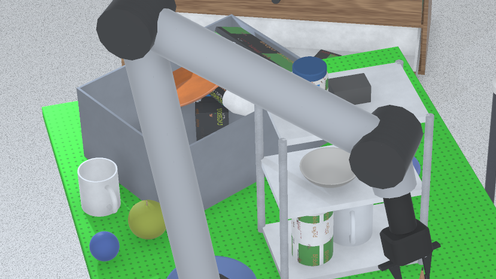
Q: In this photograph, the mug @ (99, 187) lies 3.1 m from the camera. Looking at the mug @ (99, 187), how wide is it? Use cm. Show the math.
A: Depth ≈ 310.0 cm, as given
Opposite edges: (79, 189), (118, 185)
Size in the image = √((118 − 79)² + (189 − 185)²) = 39 px
Focal length ≈ 1640 px
Real size = depth × size in the image ÷ focal length = 310.0 × 39 ÷ 1640 = 7.4 cm
